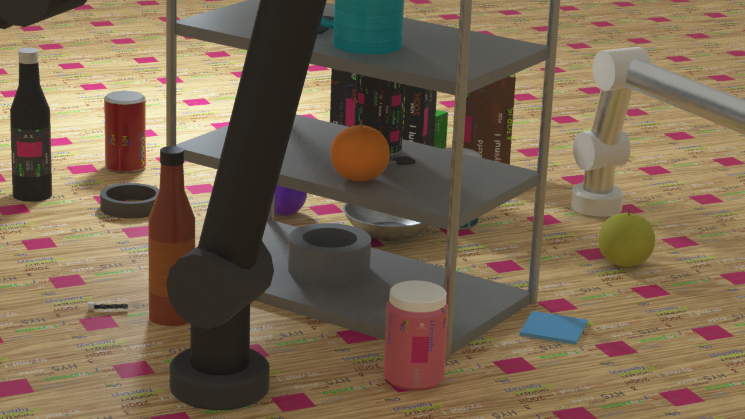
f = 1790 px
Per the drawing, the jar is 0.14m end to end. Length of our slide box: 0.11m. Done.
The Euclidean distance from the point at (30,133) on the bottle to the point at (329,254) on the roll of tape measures 0.6m.
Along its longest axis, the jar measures 0.14m.
